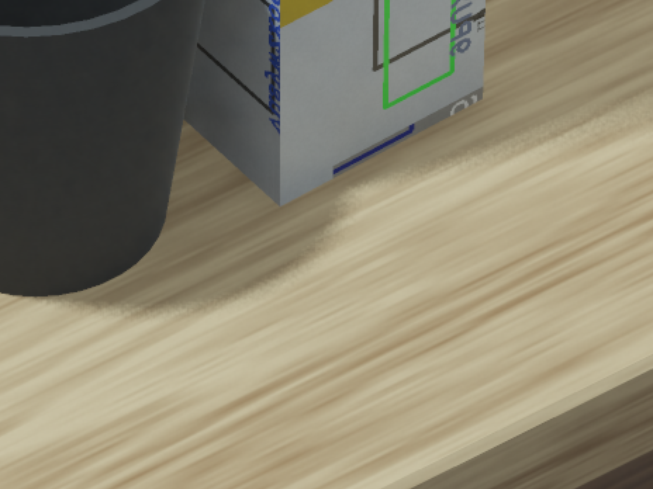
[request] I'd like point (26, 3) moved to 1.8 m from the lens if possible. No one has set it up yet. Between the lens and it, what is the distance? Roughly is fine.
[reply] around 1.7 m
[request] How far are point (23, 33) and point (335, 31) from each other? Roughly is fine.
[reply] around 0.1 m
